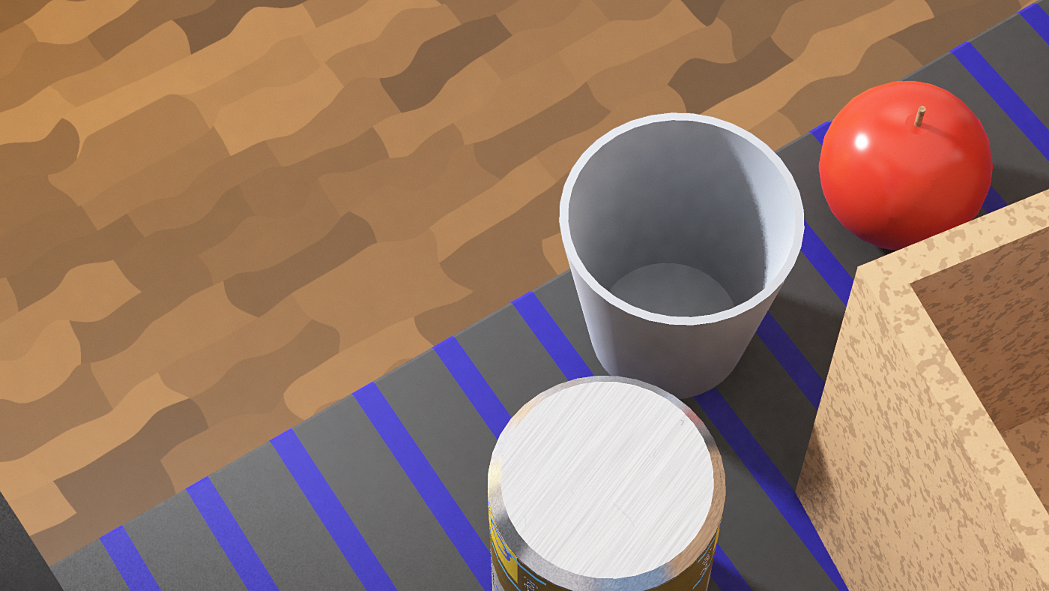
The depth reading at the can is 0.659 meters.
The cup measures 0.082 meters across.
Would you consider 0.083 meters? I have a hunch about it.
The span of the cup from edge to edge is 0.082 meters.
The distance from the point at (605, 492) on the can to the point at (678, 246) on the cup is 0.173 meters.
